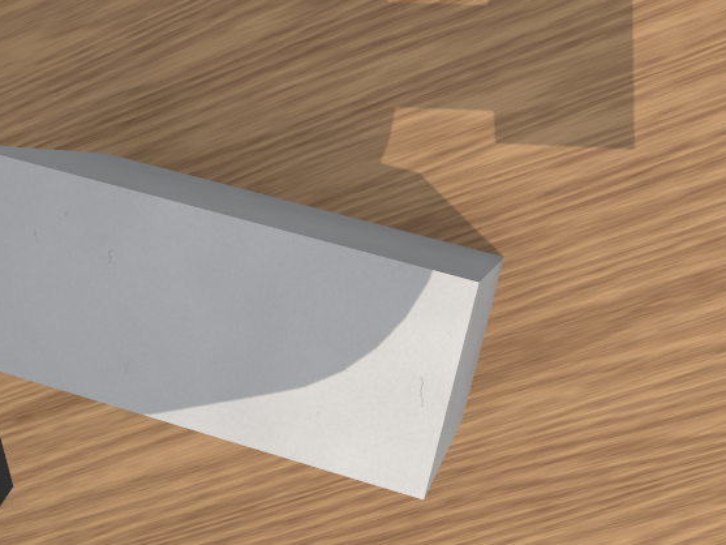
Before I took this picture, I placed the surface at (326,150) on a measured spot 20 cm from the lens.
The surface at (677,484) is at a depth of 18.8 cm.
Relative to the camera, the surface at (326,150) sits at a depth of 20 cm.
